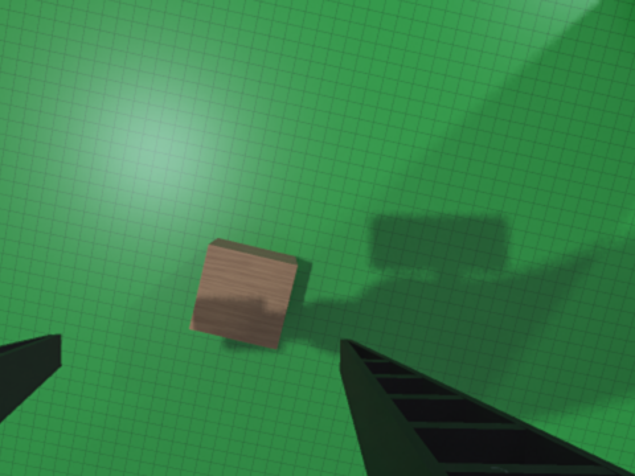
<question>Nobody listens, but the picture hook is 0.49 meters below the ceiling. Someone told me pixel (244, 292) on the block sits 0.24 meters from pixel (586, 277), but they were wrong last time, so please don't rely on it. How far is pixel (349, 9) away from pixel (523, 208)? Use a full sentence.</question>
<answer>The straight-line distance between pixel (349, 9) and pixel (523, 208) is 0.15 meters.</answer>
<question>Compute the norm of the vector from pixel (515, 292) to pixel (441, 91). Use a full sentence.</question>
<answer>The 3D distance between pixel (515, 292) and pixel (441, 91) comes to 0.13 meters.</answer>
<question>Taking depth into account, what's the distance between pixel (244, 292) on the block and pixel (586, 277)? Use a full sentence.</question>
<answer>The distance from pixel (244, 292) on the block to pixel (586, 277) is 0.2 meters.</answer>
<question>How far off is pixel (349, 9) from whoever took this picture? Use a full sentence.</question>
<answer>The range from the camera to pixel (349, 9) is 0.26 meters.</answer>
